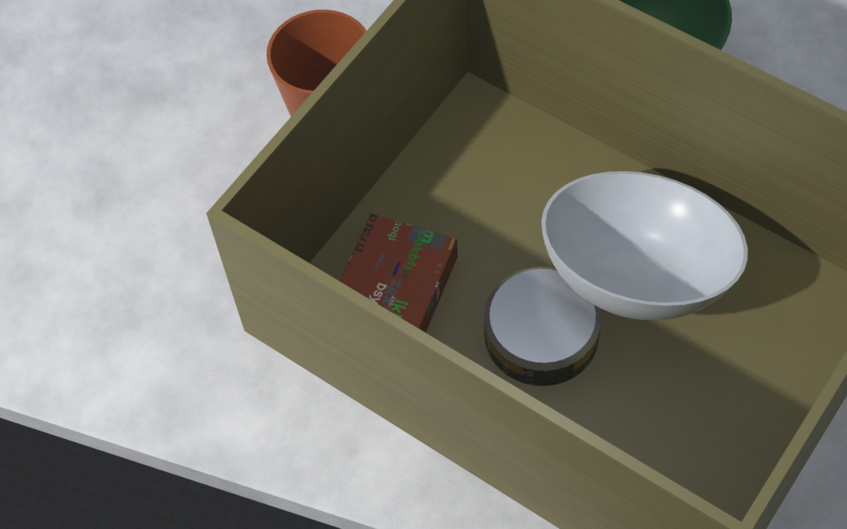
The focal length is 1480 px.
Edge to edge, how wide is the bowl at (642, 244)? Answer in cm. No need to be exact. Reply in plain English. About 15 centimetres across.
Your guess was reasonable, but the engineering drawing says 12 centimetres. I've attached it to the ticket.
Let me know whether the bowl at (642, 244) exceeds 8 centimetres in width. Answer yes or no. yes
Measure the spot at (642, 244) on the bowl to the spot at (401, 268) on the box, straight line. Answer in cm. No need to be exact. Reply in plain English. 15 centimetres
